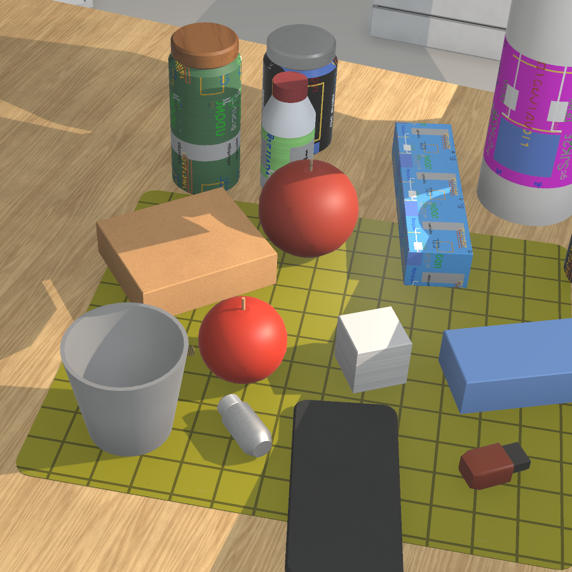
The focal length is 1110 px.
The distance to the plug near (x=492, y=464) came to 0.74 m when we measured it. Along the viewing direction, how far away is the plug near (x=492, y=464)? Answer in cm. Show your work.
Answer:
Depth ≈ 74.0 cm (given)
No estimate is needed, so the answer is 74.0 cm.
